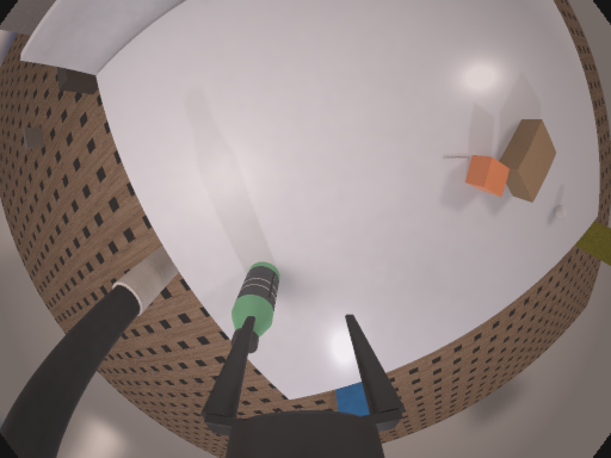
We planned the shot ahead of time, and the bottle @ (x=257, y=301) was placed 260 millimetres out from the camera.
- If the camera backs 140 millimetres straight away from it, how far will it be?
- 400 millimetres
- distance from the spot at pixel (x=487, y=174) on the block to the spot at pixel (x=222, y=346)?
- 1969 millimetres
